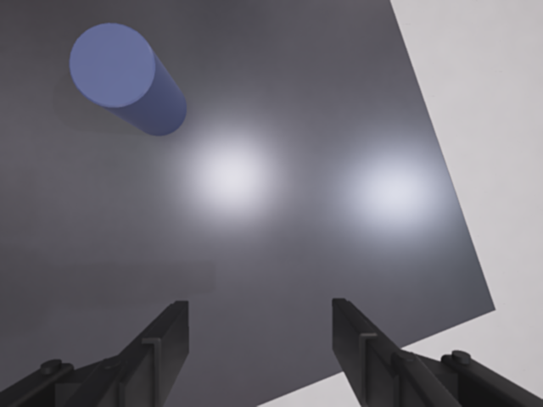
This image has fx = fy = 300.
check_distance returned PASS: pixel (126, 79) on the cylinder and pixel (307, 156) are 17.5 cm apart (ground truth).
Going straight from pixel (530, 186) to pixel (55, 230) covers 142.1 cm.
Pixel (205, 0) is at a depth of 29.9 cm.
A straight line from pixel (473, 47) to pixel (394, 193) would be 111.6 cm long.
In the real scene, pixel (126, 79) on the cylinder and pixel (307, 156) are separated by 17.5 cm, point to point.
